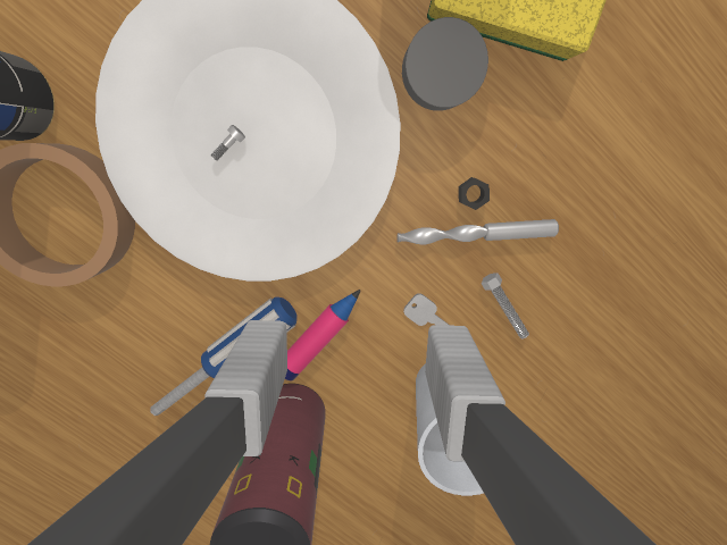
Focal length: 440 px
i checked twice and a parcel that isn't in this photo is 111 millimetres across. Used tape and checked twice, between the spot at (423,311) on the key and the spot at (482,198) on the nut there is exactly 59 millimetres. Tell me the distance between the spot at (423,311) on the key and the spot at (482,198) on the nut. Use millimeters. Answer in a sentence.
The segment joining the spot at (423,311) on the key and the spot at (482,198) on the nut has a length of 59 millimetres.
